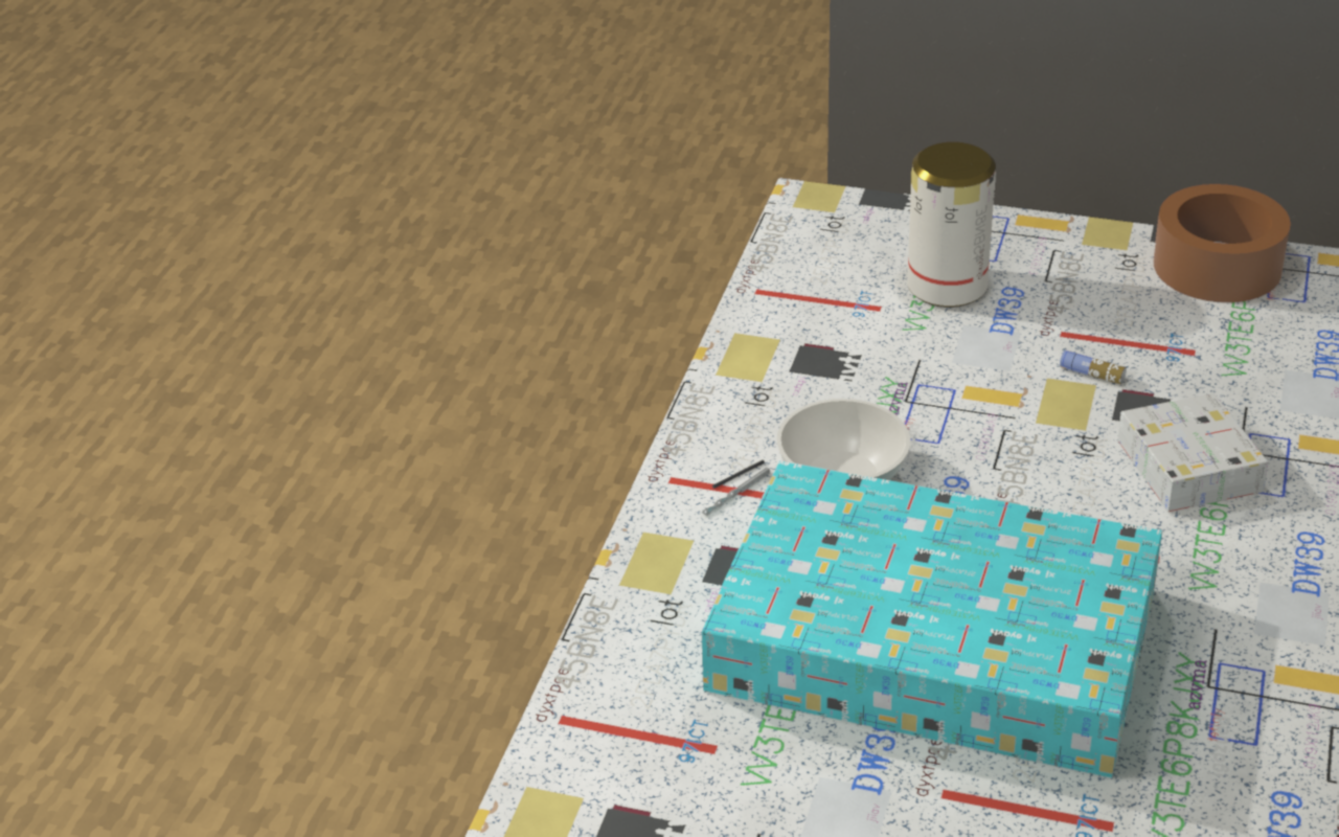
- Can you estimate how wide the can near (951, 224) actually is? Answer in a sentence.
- I'd put it at 0.06 m.
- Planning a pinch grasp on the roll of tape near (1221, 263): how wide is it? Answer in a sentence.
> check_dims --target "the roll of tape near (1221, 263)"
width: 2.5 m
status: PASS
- Roughly 0.1 m. The 2.5 m figure must have the wrong number or unit.
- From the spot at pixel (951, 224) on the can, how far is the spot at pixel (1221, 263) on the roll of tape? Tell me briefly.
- ~0.22 m
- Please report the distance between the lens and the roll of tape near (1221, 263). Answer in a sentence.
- Its depth is about 1.72 m.
